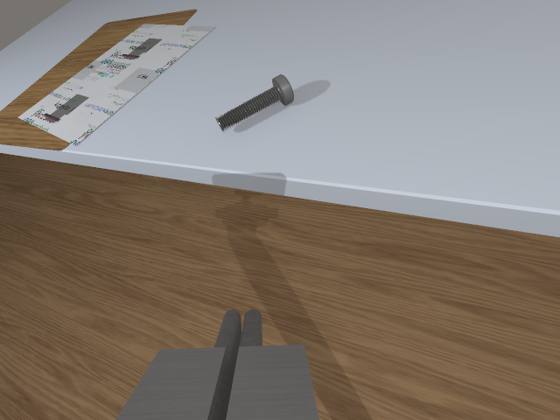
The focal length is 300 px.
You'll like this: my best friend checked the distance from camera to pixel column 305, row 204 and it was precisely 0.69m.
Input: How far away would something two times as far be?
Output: 1.38m
